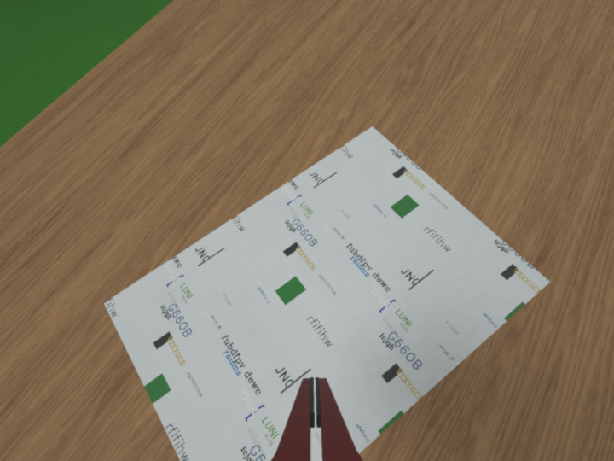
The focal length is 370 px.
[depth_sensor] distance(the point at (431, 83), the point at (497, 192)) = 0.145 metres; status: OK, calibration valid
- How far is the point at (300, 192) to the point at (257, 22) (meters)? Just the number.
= 0.262
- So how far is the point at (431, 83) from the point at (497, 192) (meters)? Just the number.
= 0.145
